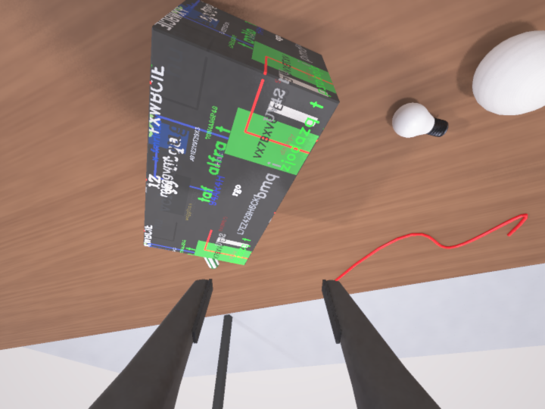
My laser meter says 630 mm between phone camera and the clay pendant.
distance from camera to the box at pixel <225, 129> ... 125 mm
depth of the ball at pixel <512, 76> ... 136 mm
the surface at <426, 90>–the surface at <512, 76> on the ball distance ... 47 mm
